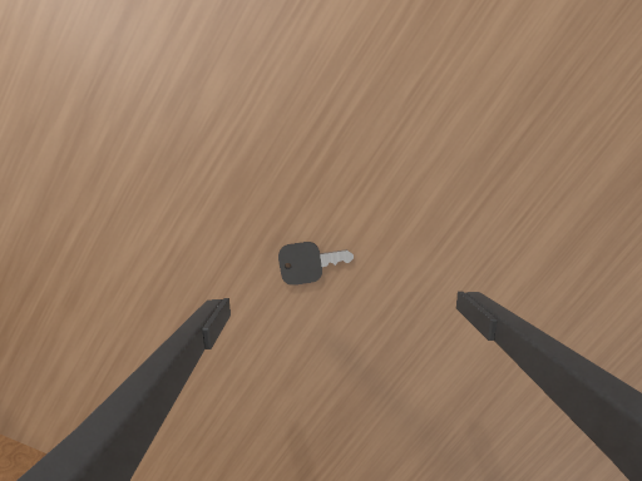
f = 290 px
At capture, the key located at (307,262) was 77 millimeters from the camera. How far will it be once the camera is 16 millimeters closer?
That comes to 61 millimeters.
